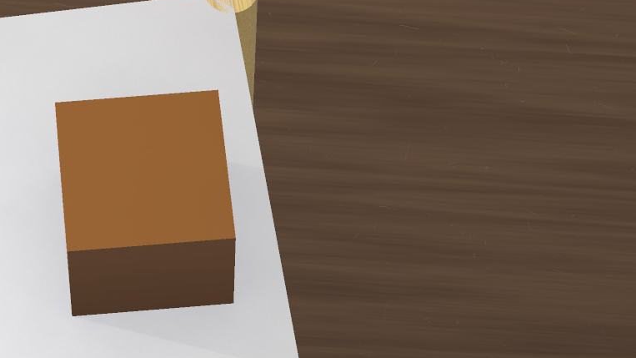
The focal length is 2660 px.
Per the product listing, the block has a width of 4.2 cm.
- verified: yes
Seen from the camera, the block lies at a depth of 66.9 cm.
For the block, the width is 4.2 cm.
